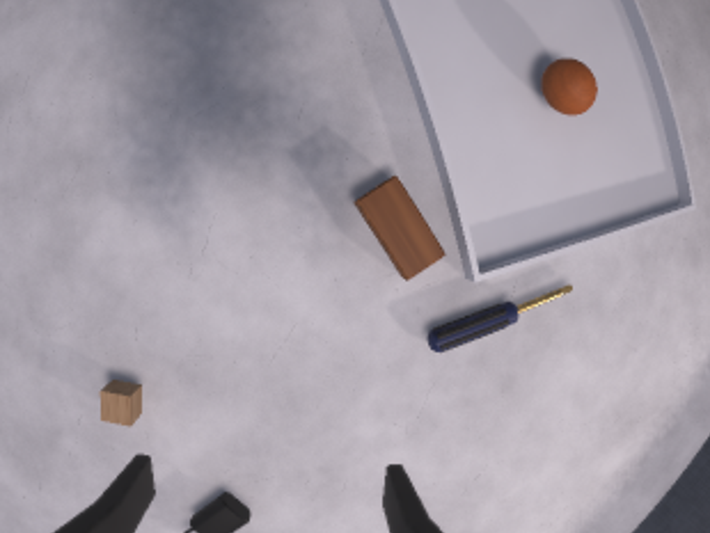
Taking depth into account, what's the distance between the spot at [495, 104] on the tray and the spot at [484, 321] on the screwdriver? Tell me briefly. Roughly 0.15 m in a straight line.
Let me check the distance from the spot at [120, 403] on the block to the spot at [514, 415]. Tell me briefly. I get 0.28 m.
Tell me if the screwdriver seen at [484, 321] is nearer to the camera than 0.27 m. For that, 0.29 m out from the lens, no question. Nope.
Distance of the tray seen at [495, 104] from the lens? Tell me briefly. The depth is 0.29 m.
